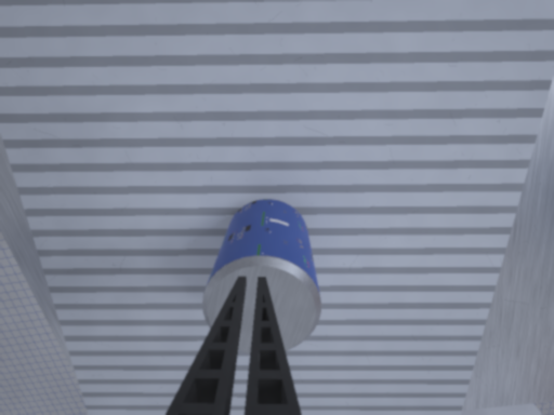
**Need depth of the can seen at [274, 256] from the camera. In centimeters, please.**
18.5

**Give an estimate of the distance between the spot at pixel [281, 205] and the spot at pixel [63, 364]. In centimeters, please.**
140.8

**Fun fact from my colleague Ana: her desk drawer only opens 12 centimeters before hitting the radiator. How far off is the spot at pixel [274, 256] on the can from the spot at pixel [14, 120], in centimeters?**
24.9

